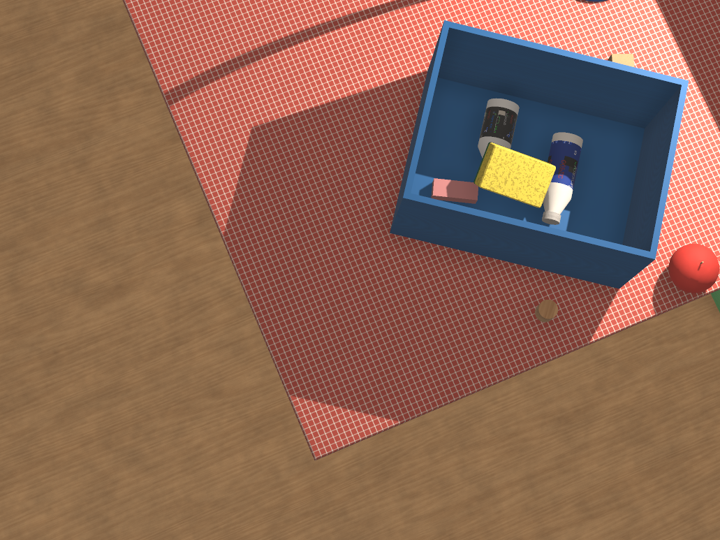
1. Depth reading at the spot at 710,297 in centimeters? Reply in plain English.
The distance from the camera to the spot at 710,297 is 318 cm.
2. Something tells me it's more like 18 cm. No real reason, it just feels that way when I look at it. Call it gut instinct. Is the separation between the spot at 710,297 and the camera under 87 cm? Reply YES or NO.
NO
